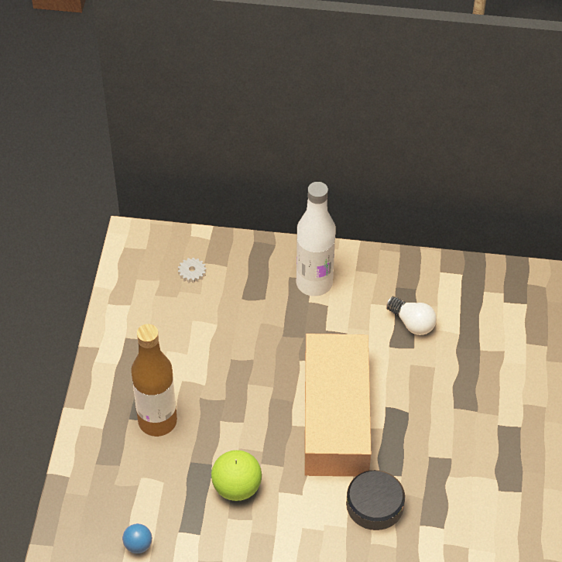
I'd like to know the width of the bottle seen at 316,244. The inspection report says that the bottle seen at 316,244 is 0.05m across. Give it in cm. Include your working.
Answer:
True size = 5.0 cm (from the question)
No estimate is needed, so the answer is 5.0 cm.
